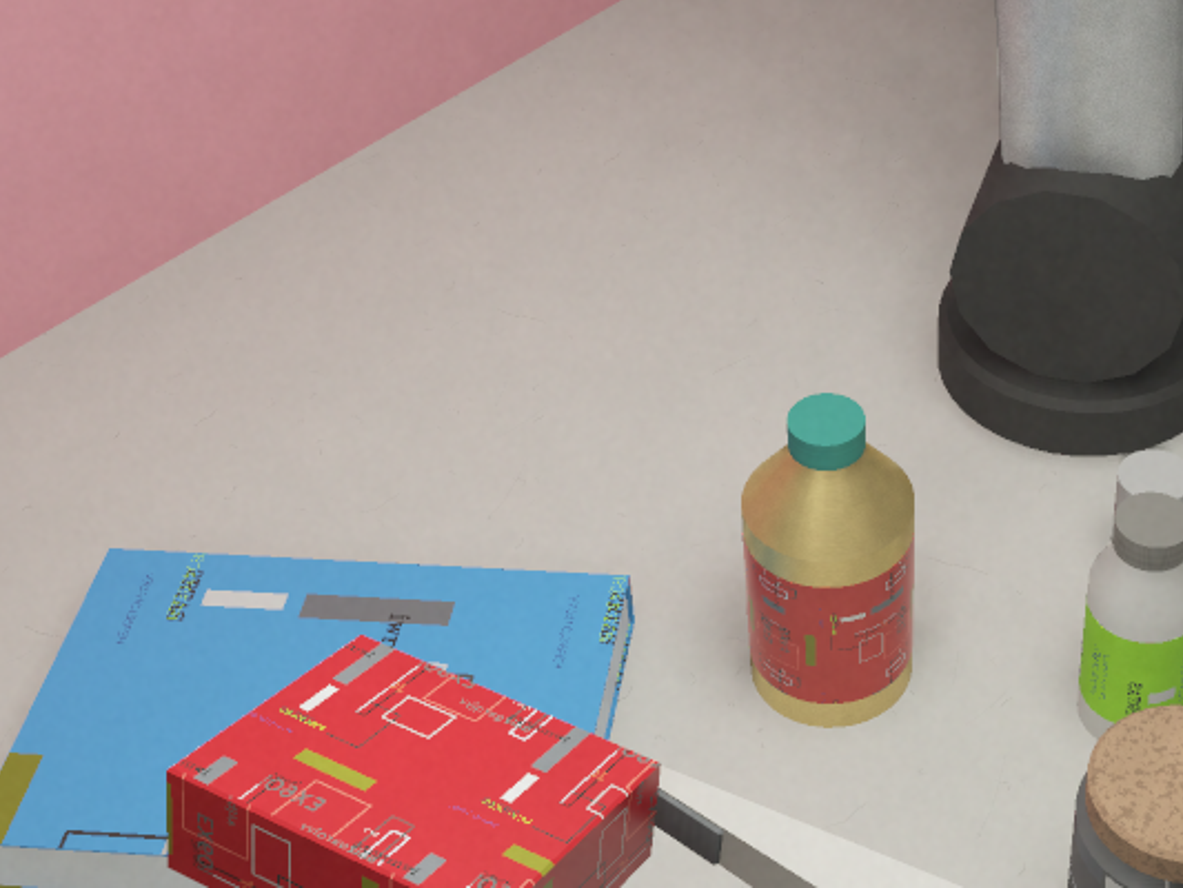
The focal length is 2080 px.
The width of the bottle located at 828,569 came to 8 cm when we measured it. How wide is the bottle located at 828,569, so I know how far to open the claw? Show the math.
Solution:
Physical size = 8.0 cm (your figure)
No estimate is needed, so the answer is 8.0 cm.
